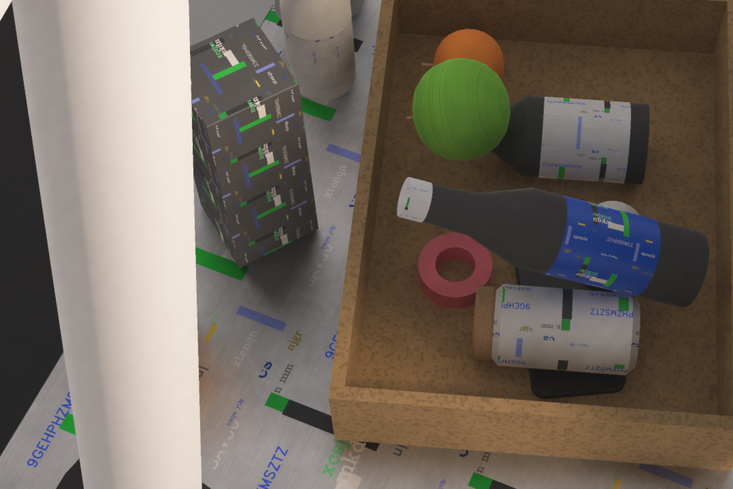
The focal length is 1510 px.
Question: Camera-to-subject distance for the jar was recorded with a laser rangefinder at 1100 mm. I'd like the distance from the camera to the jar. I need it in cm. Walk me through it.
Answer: Depth = 110.0 cm (from the question)
Answer: 110.0 cm
